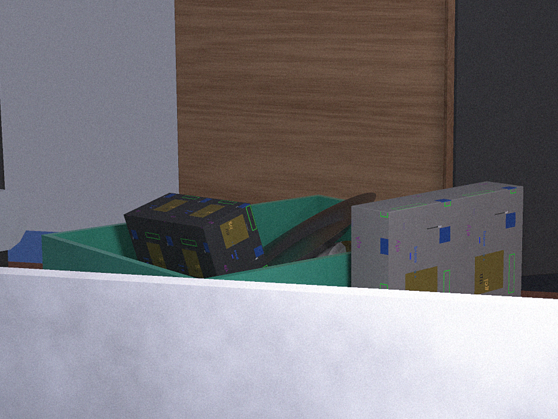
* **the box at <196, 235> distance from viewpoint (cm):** 134.5
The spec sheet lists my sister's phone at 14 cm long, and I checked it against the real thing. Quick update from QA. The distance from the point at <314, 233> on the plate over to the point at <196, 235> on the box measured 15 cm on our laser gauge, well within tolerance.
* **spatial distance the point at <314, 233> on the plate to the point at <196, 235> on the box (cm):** 15
